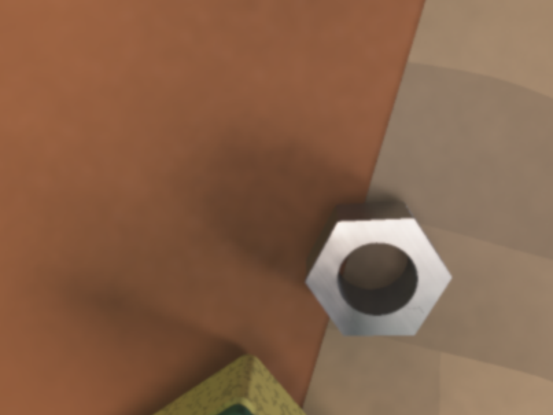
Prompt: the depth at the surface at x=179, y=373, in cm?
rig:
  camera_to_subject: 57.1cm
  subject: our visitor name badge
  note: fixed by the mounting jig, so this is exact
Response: 18.1 cm.

